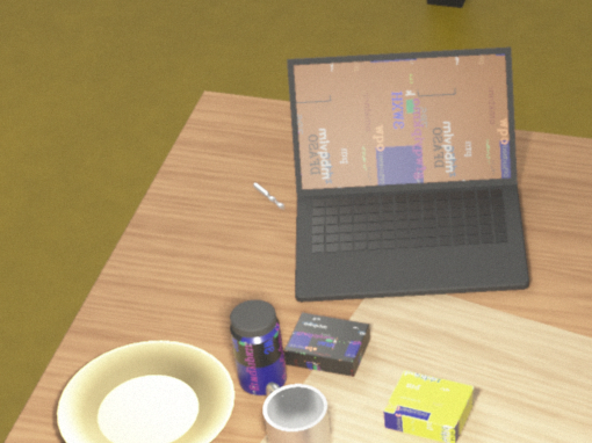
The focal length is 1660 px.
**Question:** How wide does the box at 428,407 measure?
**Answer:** approximately 0.3 feet

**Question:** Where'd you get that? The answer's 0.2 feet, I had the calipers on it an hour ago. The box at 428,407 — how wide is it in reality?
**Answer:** 0.2 feet

